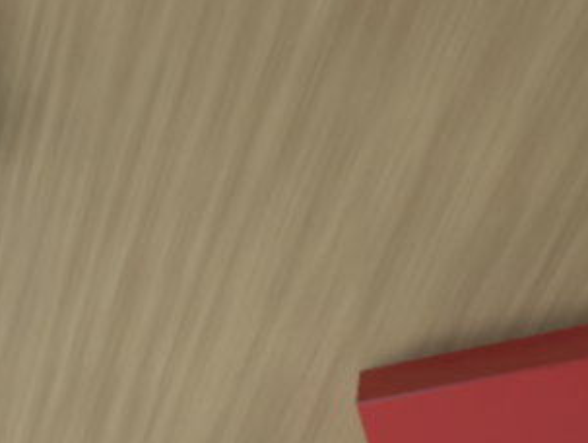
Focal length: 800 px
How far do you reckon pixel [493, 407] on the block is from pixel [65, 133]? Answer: 11.2 centimetres
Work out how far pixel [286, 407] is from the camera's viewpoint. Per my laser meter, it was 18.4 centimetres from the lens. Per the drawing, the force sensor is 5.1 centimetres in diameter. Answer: 18.4 centimetres
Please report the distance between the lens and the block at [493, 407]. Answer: 15.9 centimetres
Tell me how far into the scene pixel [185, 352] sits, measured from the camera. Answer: 18.4 centimetres
